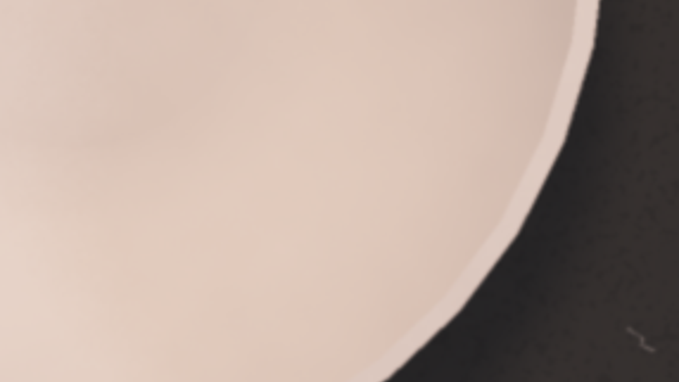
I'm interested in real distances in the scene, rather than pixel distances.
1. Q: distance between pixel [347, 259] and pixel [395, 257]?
about 0.9 cm
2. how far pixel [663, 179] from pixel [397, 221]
about 5.3 cm
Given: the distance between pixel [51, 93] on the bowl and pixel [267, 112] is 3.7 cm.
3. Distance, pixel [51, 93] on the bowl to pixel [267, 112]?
3.7 cm
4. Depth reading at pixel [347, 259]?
about 19.9 cm
